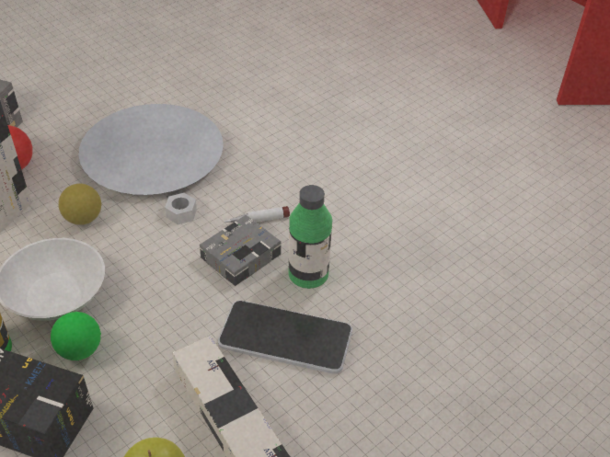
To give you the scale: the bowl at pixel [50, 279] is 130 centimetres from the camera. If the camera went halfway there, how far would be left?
It works out to 65 centimetres.

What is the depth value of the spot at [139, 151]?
153.6 centimetres from the camera.

